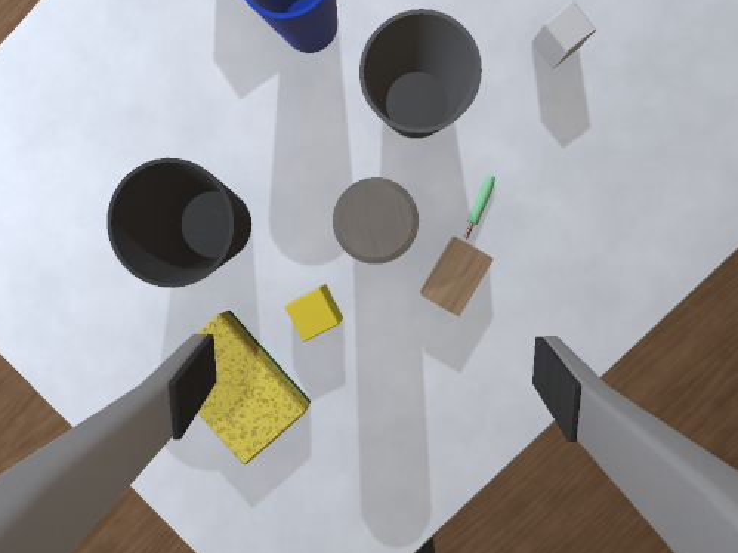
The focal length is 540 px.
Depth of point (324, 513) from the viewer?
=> 48.3 centimeters
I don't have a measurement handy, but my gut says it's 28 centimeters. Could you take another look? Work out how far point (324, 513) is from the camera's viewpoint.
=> 48.3 centimeters
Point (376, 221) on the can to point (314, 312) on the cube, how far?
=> 13.5 centimeters
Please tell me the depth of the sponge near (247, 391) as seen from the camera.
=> 45 centimeters
